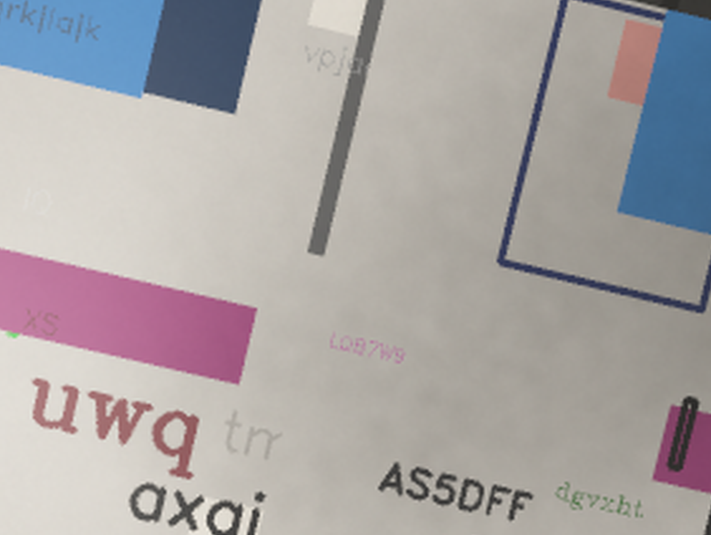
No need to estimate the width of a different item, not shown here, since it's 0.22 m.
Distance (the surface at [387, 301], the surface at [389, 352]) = 0.009 m
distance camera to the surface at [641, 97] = 0.219 m
